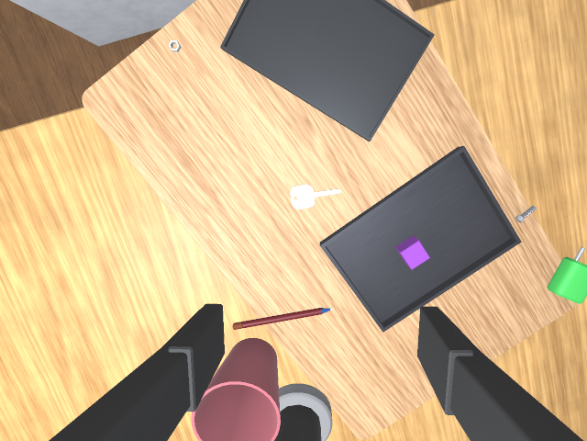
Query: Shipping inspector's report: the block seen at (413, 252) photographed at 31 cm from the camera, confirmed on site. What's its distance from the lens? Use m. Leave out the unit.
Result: 0.31
